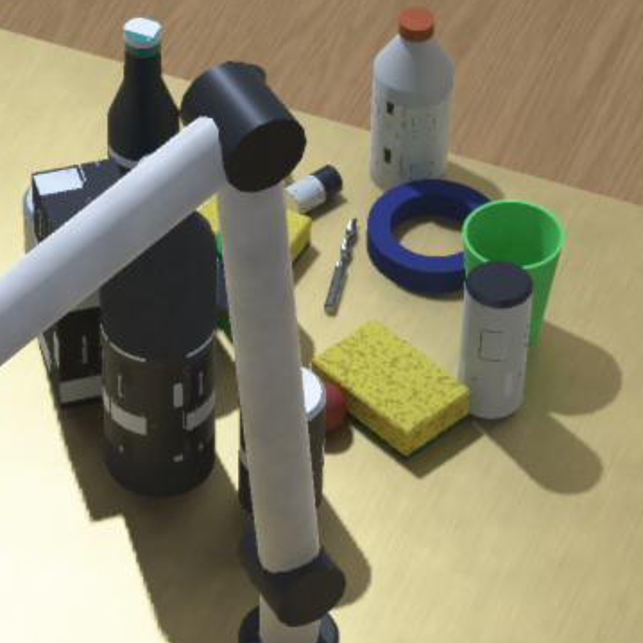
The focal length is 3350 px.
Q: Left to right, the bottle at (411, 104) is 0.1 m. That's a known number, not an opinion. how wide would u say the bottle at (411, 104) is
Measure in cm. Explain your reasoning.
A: Physical size ≈ 10.0 cm, as given
Answer: 10.0 cm
